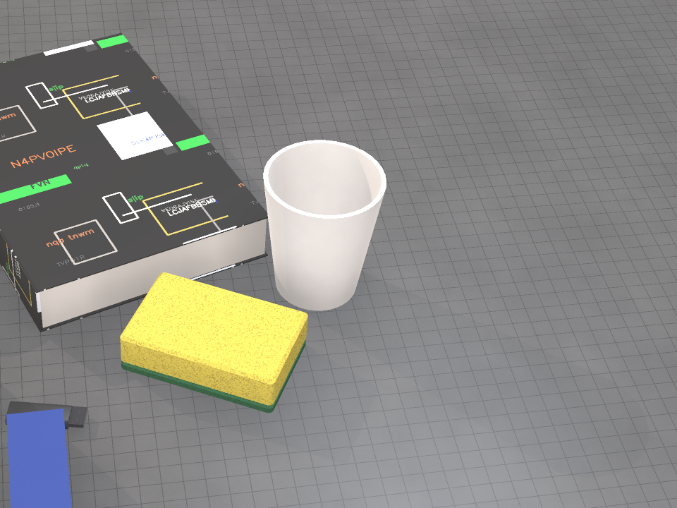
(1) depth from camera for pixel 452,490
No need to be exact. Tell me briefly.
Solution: Looks like 82 centimetres.
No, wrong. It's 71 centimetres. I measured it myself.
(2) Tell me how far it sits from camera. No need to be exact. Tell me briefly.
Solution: Depth: 71 centimetres.
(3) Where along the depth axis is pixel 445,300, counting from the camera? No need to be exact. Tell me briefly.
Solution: 81 centimetres from the camera.
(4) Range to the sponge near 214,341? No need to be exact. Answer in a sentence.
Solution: The depth is 74 centimetres.
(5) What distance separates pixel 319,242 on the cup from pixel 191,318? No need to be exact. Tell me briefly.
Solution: 8 centimetres
